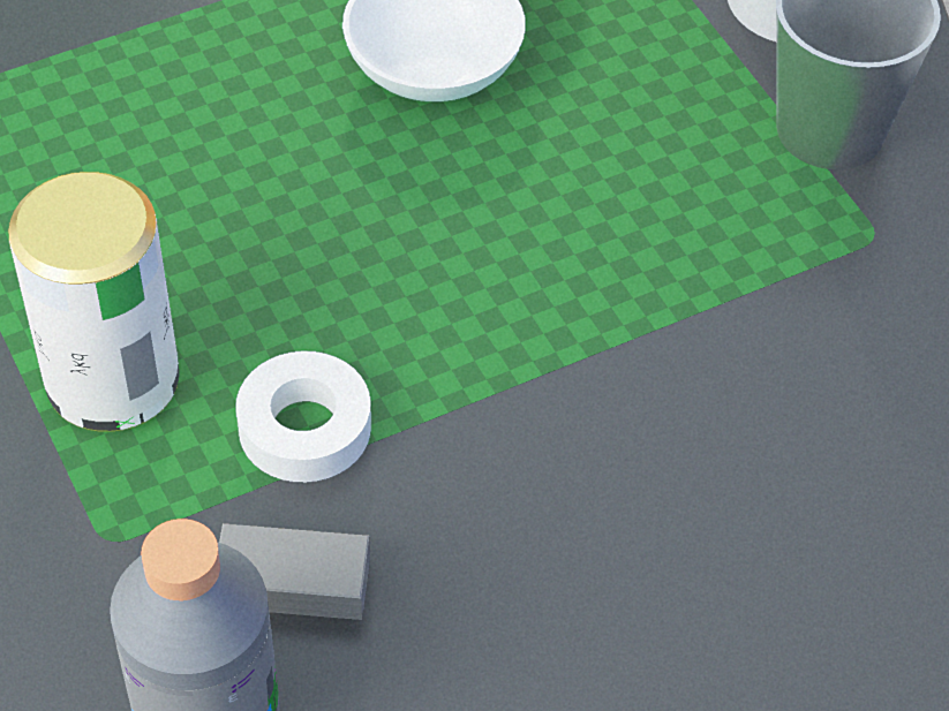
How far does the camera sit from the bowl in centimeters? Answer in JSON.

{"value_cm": 119.6}

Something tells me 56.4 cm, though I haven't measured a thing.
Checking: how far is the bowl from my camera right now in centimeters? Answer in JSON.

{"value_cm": 119.6}

